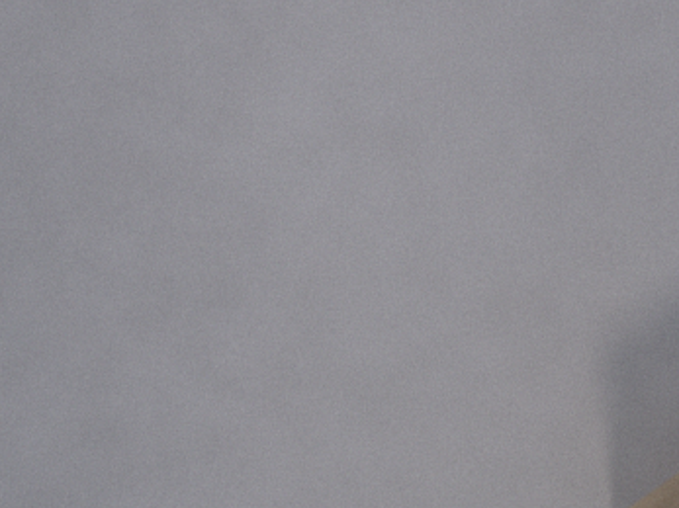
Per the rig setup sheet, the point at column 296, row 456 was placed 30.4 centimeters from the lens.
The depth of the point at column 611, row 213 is 28.6 centimeters.
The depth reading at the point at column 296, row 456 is 30.4 centimeters.
